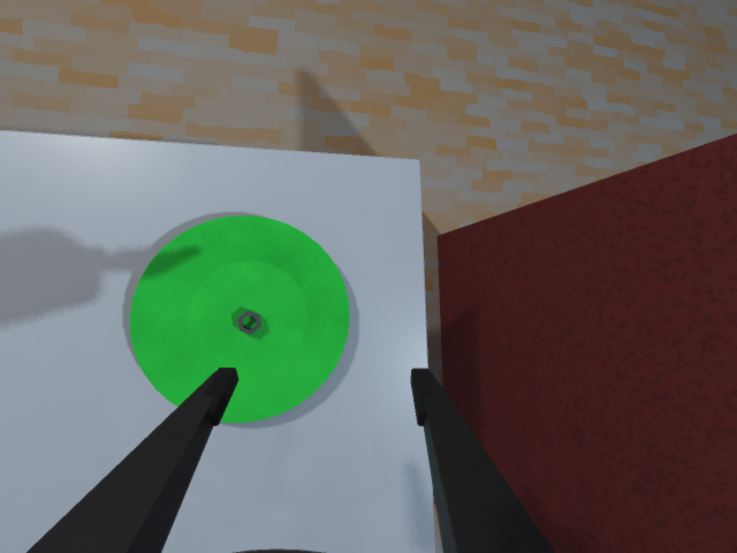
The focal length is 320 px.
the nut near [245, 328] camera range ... 296 mm
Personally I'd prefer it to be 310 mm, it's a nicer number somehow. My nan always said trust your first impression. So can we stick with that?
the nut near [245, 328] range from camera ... 296 mm
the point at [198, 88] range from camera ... 867 mm
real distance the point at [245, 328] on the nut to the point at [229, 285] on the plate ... 45 mm
